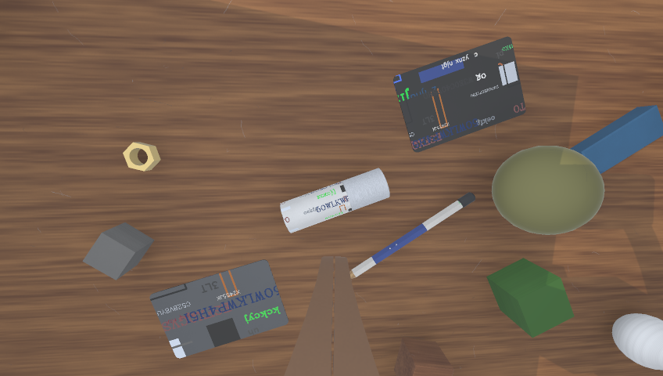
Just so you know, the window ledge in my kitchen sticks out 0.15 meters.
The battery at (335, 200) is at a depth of 0.176 meters.
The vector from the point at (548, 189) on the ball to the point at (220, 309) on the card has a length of 0.224 meters.
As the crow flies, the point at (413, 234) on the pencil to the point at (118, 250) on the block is 0.19 meters.
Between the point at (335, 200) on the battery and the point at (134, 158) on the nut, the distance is 0.13 meters.
